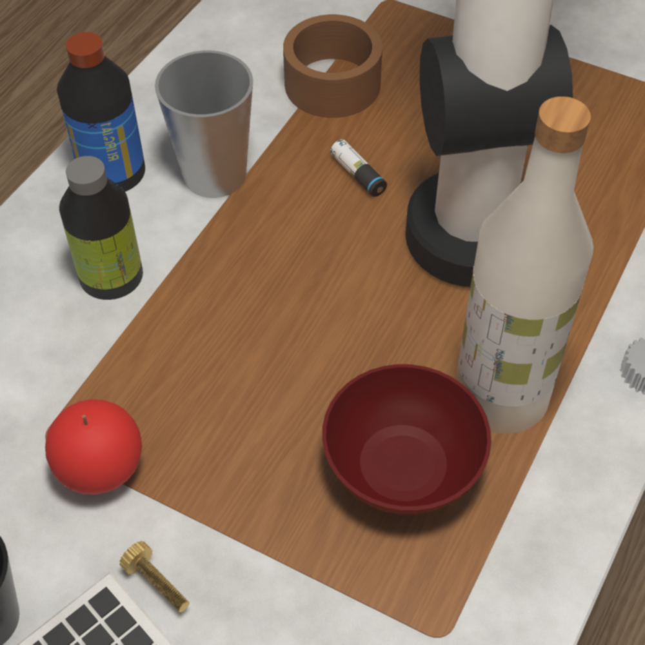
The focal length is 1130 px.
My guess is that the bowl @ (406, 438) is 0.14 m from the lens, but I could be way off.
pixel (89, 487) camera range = 0.815 m.
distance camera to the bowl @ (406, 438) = 0.873 m.
